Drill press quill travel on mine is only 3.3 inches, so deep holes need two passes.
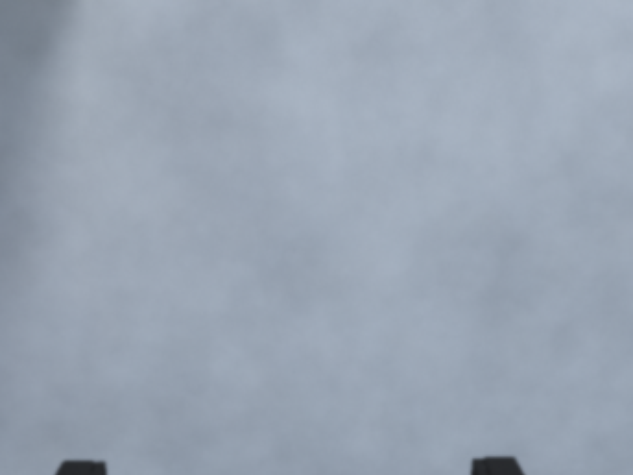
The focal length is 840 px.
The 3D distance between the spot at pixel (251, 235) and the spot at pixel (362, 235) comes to 2.3 inches.
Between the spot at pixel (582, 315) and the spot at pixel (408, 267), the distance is 3.9 inches.
